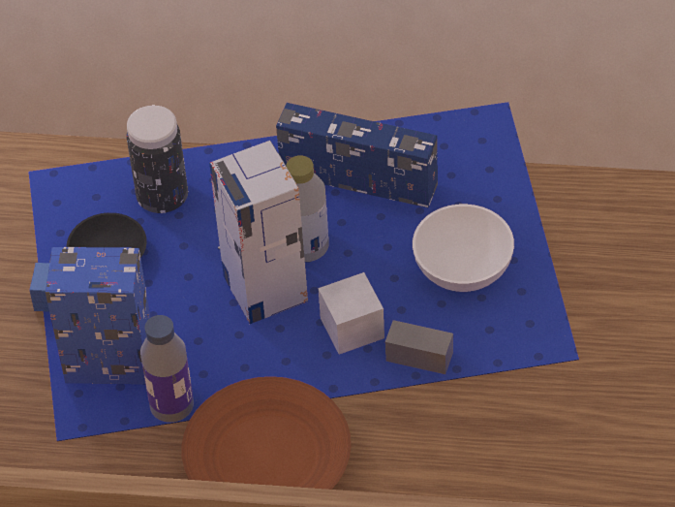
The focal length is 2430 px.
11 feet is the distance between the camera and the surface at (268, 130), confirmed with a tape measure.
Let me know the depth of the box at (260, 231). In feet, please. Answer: ~8.5 feet
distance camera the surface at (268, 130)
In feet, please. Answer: 11 feet
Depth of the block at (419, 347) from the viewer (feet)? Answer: ~8.7 feet
